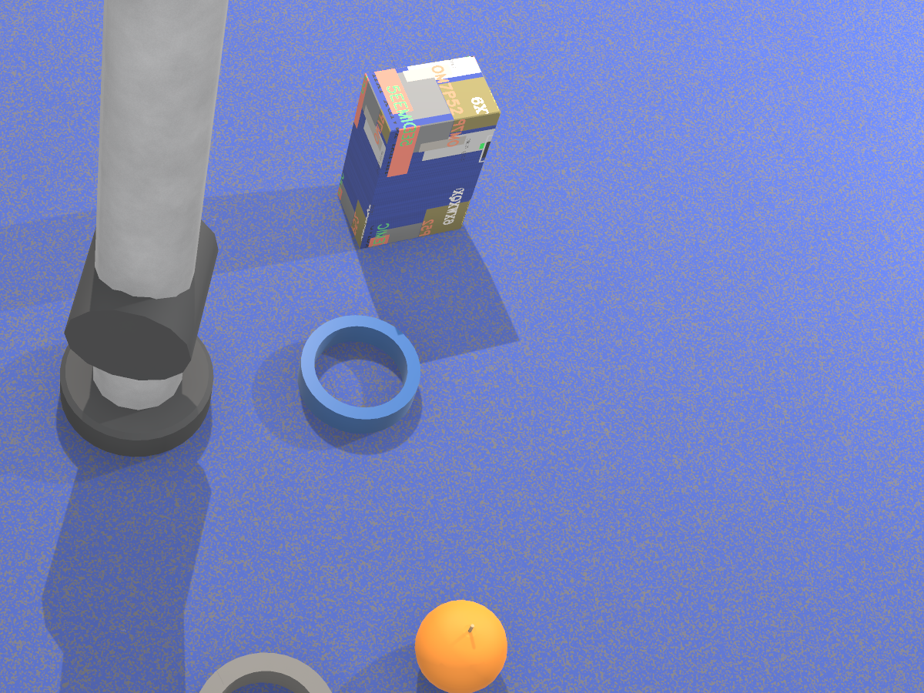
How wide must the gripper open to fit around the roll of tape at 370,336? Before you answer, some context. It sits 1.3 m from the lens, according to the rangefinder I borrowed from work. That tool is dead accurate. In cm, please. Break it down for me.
Depth = 130.0 cm (from the question)
Edge pixels: (301, 355), (415, 393)
Size in pixels = sqrt((415 - 301)^2 + (393 - 355)^2) = 120 px
Focal length: about 1660 px
Physical size = depth * size in pixels / focal length = 130.0 * 120 / 1660 = 9.4 cm
